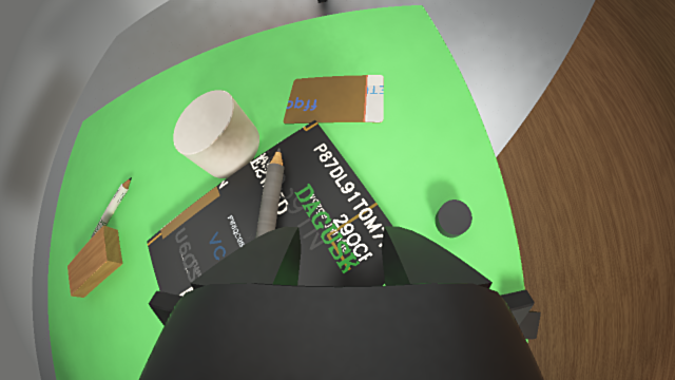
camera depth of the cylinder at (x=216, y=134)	163 mm
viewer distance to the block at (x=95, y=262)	179 mm
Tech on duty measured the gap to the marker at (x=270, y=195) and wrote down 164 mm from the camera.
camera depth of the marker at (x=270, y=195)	164 mm
